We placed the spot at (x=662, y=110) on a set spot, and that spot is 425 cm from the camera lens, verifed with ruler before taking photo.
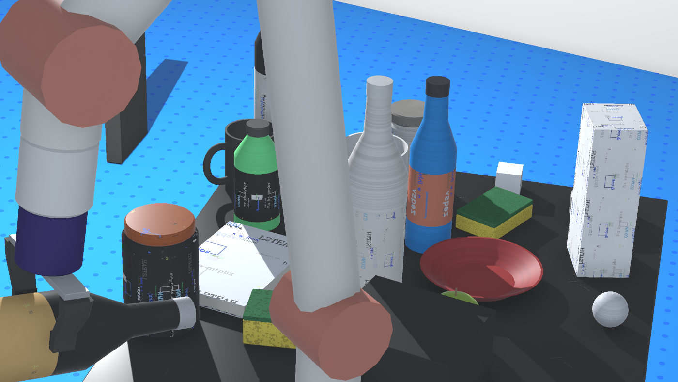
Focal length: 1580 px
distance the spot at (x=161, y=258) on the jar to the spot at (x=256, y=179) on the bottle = 29 cm
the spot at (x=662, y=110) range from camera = 425 cm
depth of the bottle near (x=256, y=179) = 204 cm
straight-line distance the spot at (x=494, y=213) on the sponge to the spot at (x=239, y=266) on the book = 36 cm
